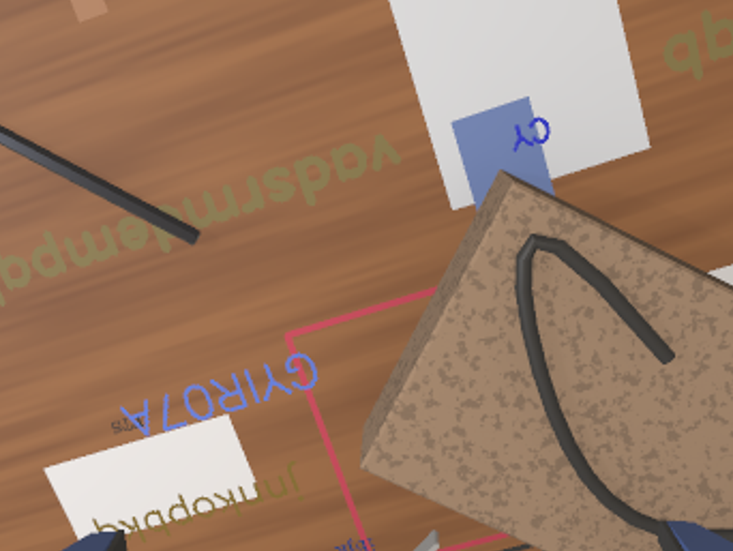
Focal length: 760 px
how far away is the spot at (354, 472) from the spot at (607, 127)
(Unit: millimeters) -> 110
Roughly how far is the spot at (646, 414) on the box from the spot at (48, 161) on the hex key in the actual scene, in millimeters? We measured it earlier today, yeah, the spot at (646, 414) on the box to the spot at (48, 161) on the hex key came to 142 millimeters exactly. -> 142
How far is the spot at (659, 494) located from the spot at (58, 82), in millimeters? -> 160
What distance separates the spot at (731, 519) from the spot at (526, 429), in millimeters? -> 51
